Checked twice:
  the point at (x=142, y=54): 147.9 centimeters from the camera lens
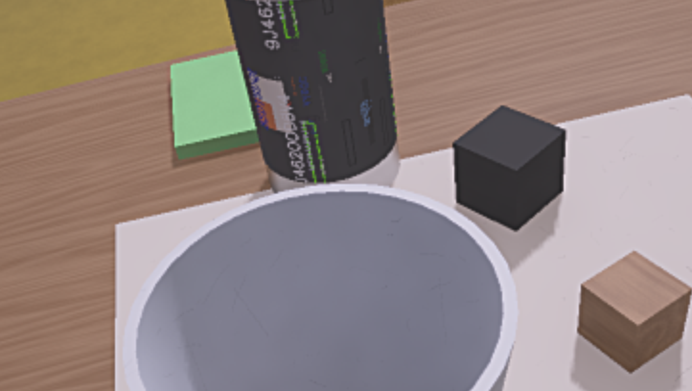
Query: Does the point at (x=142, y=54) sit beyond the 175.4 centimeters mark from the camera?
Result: No.
